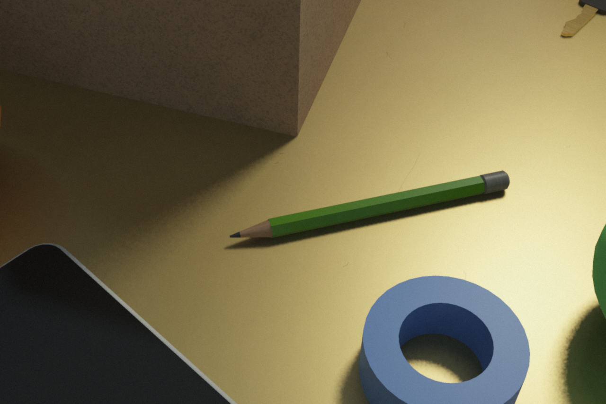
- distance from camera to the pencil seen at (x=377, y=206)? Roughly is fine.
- 13 inches.
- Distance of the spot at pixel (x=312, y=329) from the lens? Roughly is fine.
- 12 inches.
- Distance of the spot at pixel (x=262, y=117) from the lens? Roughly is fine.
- 15 inches.
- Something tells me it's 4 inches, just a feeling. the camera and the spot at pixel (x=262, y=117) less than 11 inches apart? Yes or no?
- No.
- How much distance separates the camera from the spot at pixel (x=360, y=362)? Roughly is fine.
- 11 inches.
